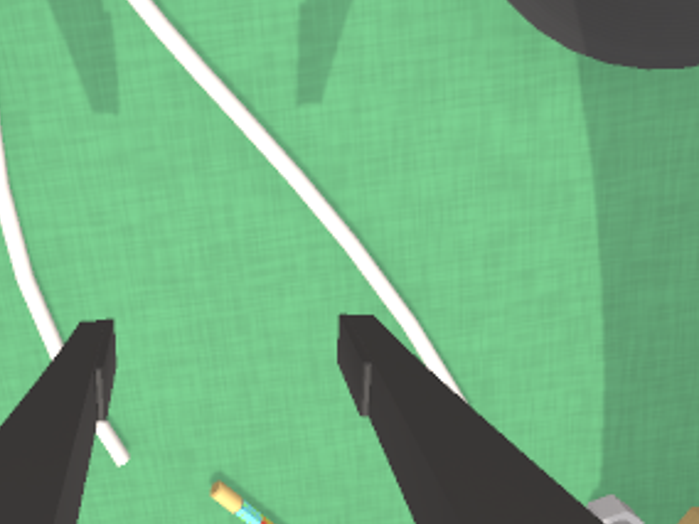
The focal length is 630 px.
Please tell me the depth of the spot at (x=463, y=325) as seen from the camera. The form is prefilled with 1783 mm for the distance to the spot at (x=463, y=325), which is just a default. Roughly 286 mm.
